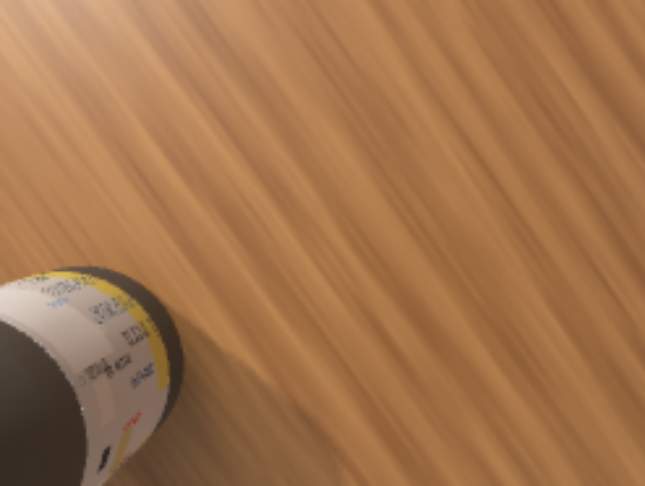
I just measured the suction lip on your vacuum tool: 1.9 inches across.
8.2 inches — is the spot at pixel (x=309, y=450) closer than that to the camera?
No.
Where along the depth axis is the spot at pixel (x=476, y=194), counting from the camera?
I'd estimate 10.1 inches.
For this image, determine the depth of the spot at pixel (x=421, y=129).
10.2 inches.
